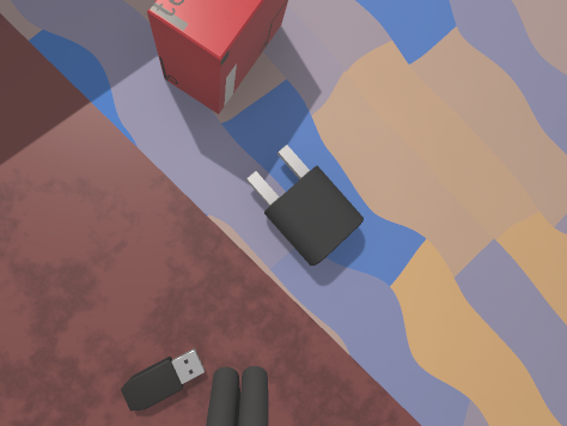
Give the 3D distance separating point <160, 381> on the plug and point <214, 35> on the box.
approx 0.16 meters
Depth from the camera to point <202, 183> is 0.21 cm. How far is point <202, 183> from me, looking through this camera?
Roughly 0.21 meters. The 0.21 cm figure must have the wrong number or unit.
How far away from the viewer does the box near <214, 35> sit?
About 0.16 meters.
